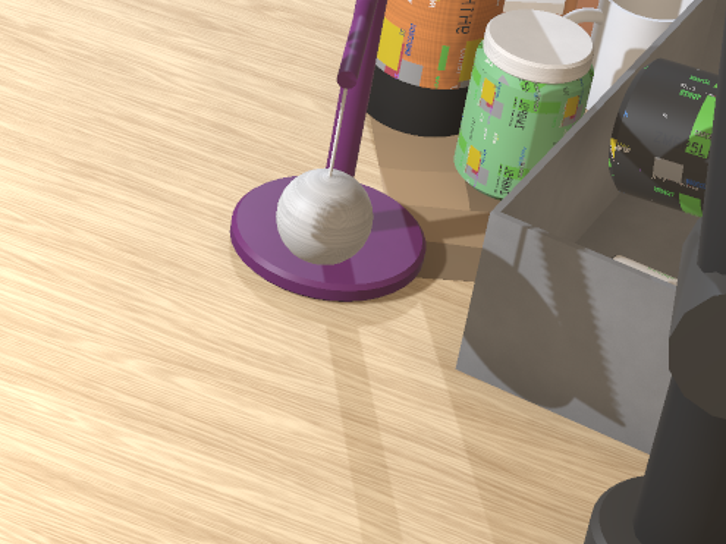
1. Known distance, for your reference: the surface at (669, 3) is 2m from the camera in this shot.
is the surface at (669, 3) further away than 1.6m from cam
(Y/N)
Y
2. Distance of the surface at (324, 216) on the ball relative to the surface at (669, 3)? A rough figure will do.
0.5m
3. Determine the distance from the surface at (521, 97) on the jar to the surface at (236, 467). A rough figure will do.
0.3m
